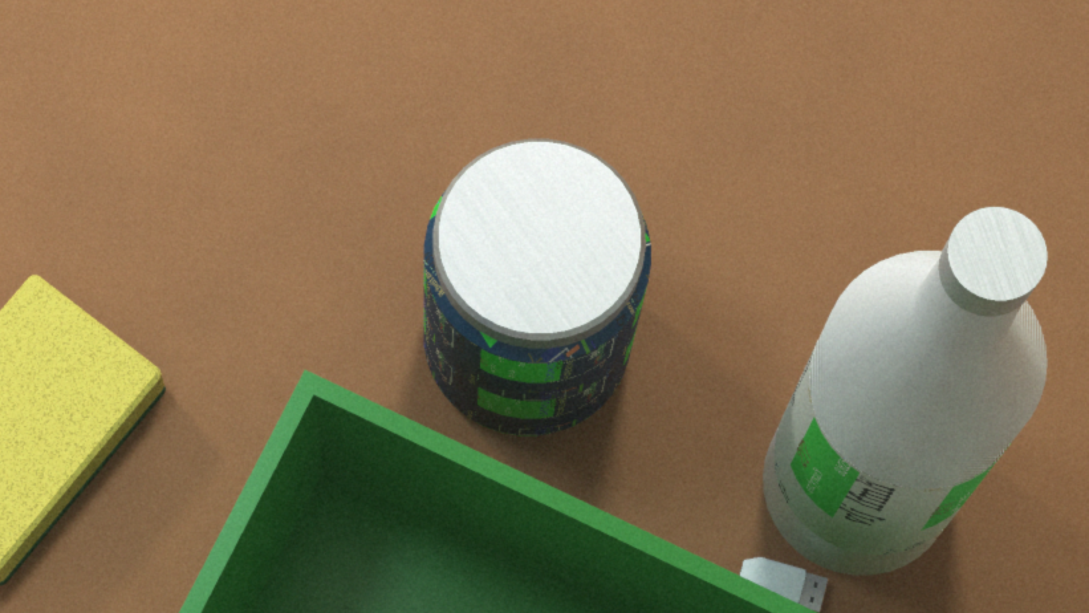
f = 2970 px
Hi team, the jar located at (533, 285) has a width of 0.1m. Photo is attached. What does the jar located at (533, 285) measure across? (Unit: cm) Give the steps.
Real span: about 10.0 cm (as stated)
Answer: 10.0 cm
